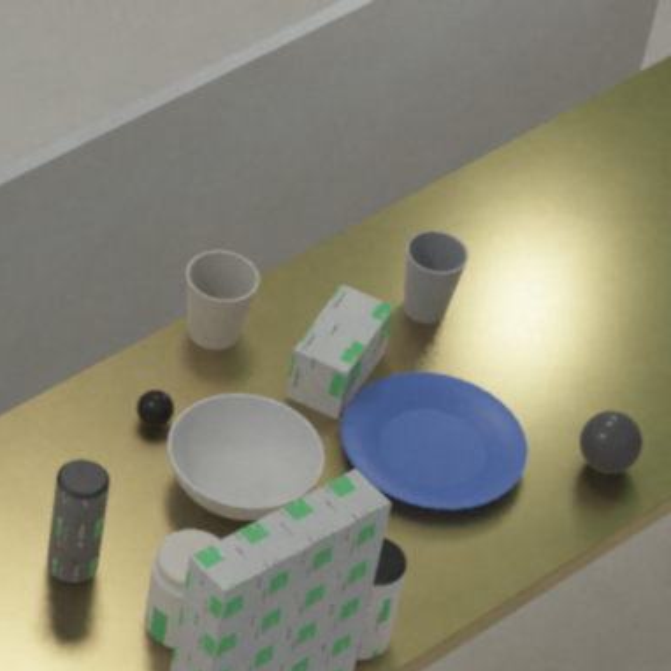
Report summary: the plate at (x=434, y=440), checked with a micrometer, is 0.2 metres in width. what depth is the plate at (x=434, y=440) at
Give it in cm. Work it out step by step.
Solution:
True span = 20.0 cm (your figure)
Endpoints: (343, 440), (526, 440)
Span in the image = 526 - 343 = 183 px
Focal length ≈ 3430 px
Depth = focal length * true span / span in the image = 3430 * 20.0 / 183 = 374.9 cm
